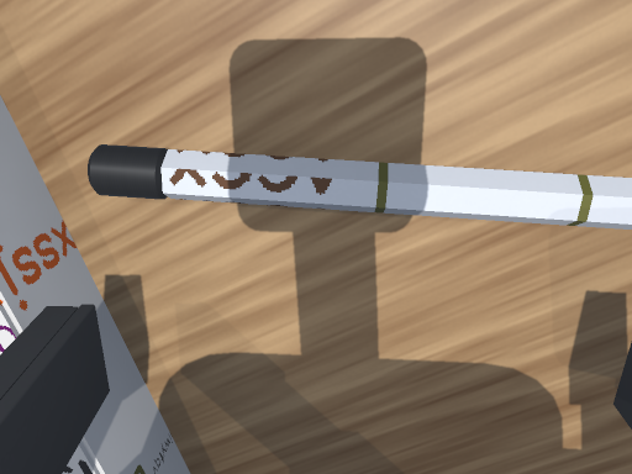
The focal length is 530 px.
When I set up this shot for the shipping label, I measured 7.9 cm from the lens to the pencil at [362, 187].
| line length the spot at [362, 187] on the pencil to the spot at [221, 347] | 4.4 cm |
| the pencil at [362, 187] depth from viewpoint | 7.9 cm |
